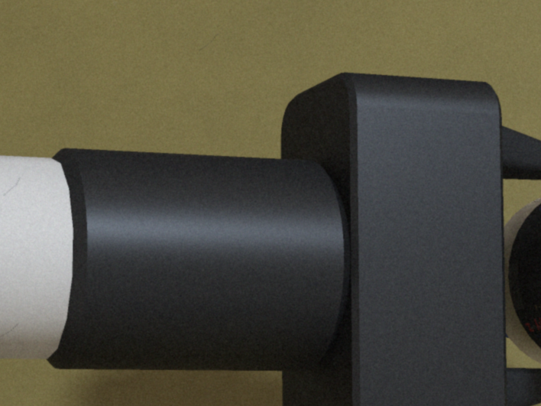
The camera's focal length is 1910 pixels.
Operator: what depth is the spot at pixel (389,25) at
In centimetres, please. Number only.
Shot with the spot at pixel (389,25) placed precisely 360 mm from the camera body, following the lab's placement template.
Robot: 36
